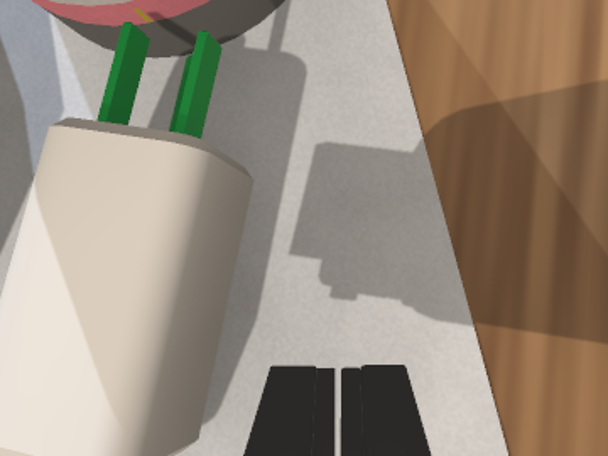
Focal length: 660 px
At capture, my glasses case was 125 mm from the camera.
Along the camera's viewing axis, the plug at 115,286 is 91 mm out.
